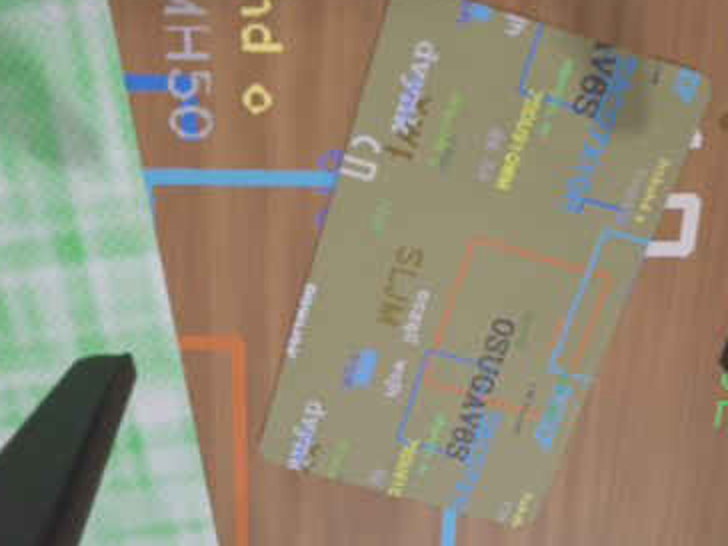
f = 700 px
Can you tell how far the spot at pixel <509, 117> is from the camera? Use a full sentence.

The spot at pixel <509, 117> sits 115 mm from the camera.

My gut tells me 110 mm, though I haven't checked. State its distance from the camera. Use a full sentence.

The range from the camera to the spot at pixel <509, 117> is 115 mm.

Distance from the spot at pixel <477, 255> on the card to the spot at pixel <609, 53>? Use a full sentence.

Measured in 3D, the distance from the spot at pixel <477, 255> on the card to the spot at pixel <609, 53> is 38 mm.

